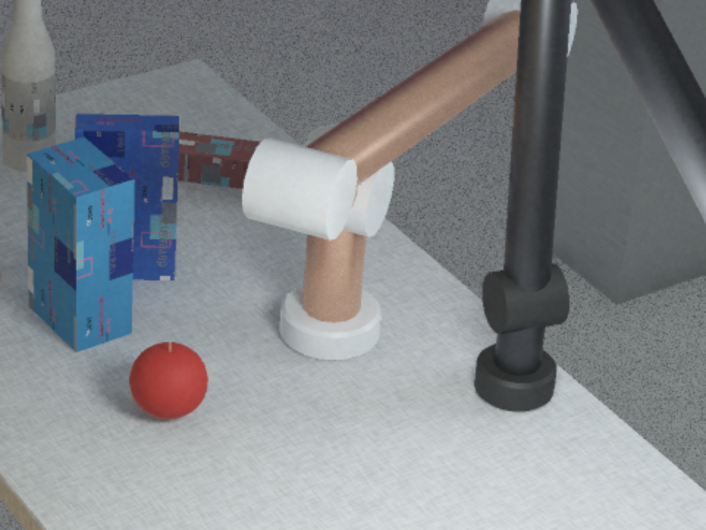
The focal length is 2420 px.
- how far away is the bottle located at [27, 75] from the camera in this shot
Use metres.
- 2.6 meters
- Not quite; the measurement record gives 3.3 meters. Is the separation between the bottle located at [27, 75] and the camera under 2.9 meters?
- No
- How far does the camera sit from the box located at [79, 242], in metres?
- 2.9 meters
